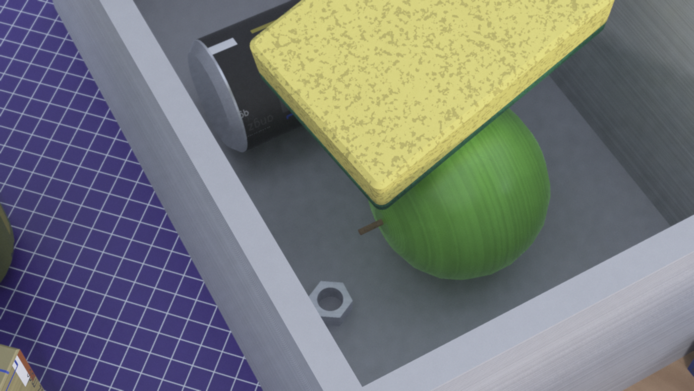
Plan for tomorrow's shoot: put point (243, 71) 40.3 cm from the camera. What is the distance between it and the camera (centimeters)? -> about 47.5 cm
